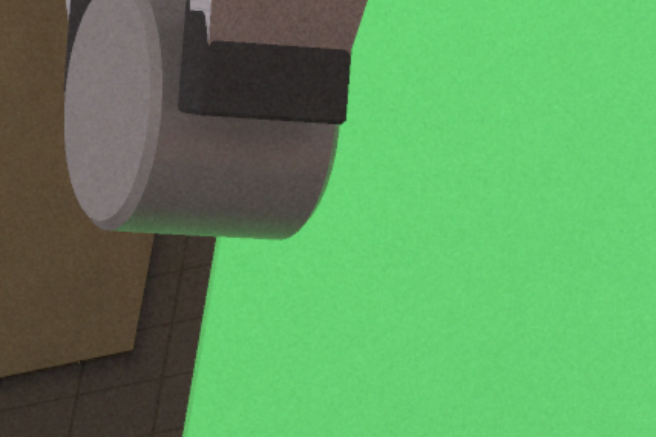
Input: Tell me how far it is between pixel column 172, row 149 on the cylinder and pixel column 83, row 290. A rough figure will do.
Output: 209 cm
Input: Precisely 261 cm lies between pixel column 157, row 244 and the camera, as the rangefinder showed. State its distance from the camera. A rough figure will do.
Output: 261 cm
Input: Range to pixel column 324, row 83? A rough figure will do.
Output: 58 cm
